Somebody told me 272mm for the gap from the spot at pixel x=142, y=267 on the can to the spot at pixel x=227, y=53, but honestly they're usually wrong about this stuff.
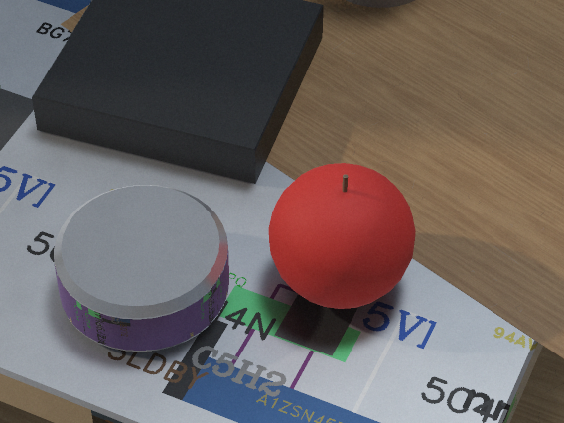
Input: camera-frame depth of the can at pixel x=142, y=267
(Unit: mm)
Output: about 744mm
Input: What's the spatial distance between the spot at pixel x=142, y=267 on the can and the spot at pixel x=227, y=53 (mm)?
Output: about 164mm
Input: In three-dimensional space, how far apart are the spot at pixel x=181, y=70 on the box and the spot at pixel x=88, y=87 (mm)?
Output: about 51mm
